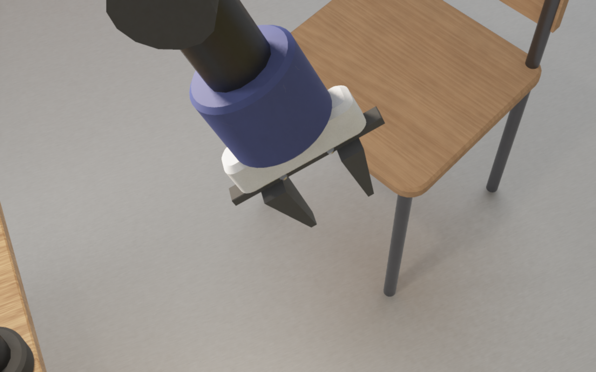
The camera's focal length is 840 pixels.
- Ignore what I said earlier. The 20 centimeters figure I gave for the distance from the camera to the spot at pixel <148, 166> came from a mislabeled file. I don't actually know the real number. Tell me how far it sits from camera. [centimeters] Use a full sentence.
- The spot at pixel <148, 166> is at a depth of 209.8 centimeters.
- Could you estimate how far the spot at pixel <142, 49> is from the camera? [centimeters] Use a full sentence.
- Measured from the camera, the spot at pixel <142, 49> is 230.4 centimeters away.
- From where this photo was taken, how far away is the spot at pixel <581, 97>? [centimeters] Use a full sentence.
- The distance from the camera to the spot at pixel <581, 97> is 218.2 centimeters.
